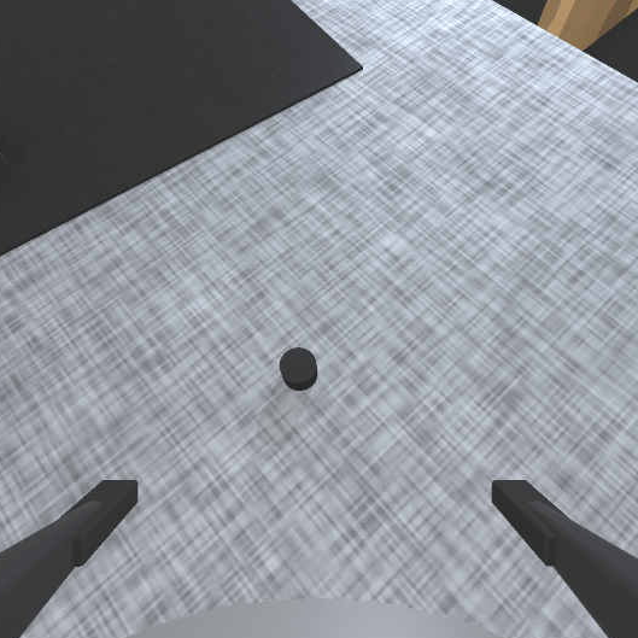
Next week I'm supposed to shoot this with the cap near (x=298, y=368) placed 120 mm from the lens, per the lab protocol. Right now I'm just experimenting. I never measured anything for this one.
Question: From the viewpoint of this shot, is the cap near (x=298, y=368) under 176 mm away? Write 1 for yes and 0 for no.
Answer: 0

